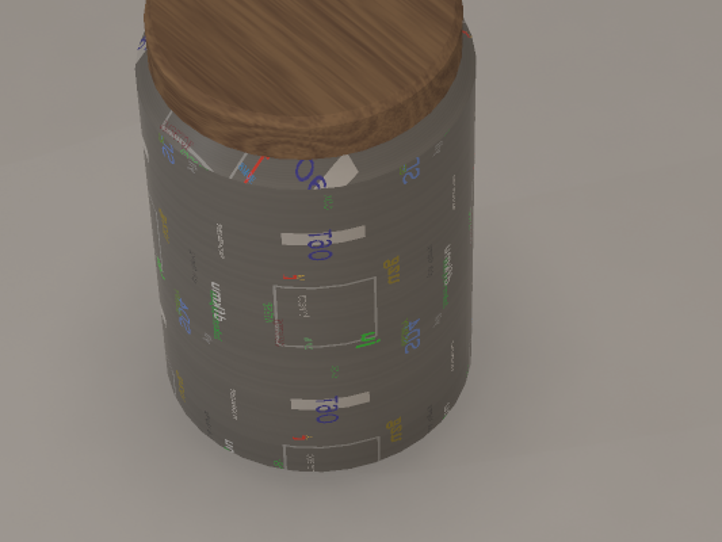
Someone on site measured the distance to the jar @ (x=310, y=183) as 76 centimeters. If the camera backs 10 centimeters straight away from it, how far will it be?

86 centimeters

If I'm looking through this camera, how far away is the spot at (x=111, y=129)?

About 94.9 centimeters

